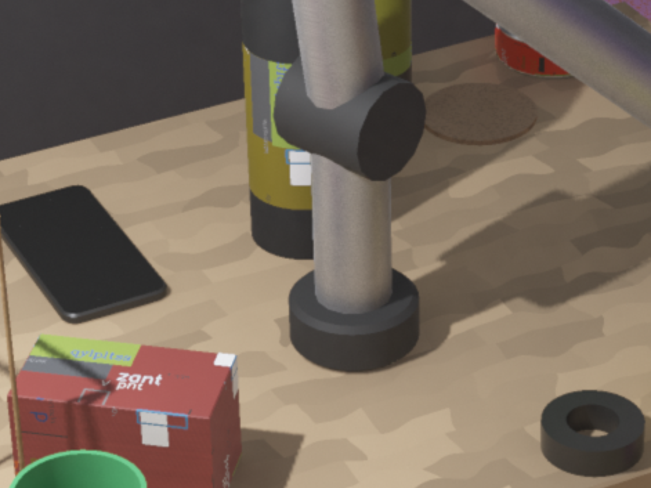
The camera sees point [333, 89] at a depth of 5.2 ft.
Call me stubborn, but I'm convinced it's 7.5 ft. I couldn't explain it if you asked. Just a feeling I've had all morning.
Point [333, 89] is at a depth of 5.2 ft.
